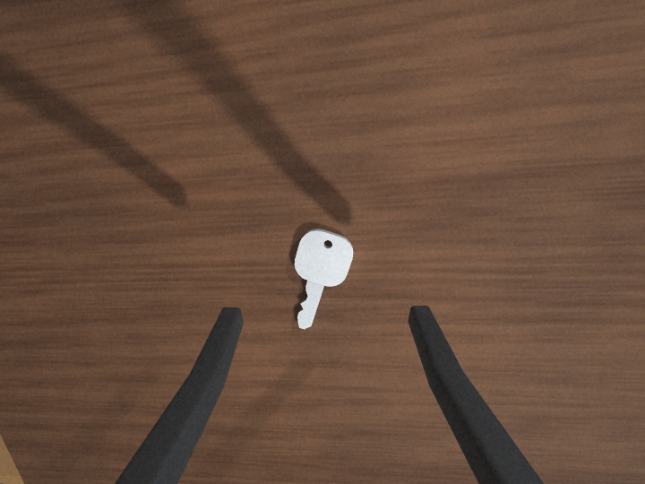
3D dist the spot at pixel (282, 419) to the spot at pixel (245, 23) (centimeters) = 20
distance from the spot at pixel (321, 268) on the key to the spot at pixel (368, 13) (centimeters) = 10
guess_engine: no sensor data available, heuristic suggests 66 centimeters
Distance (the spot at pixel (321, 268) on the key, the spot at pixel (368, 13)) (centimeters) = 10
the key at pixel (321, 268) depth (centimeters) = 14
